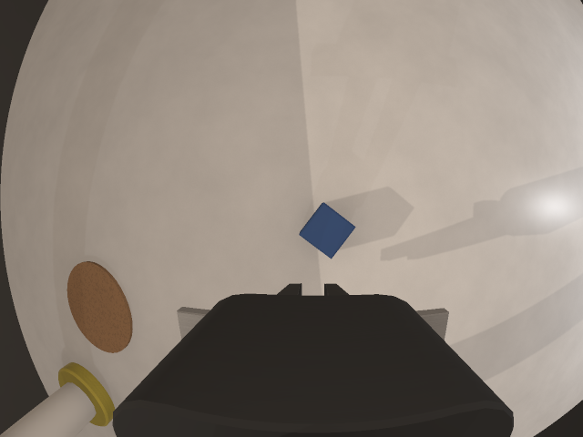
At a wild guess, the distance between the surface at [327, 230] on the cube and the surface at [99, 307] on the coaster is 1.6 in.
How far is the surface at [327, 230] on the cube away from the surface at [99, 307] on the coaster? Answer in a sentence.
Measured point to point, the surface at [327, 230] on the cube and the surface at [99, 307] on the coaster are 9.1 in apart.
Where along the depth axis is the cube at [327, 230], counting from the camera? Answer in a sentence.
The camera sees the cube at [327, 230] at a depth of 6.4 in.
